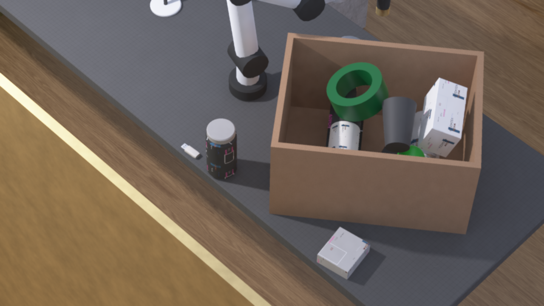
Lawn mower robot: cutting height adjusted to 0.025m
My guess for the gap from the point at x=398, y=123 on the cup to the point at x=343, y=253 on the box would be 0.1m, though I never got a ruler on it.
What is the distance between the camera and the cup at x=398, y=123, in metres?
About 2.55m.

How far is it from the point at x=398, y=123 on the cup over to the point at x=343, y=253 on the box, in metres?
About 0.28m.

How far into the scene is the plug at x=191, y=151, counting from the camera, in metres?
About 2.75m.

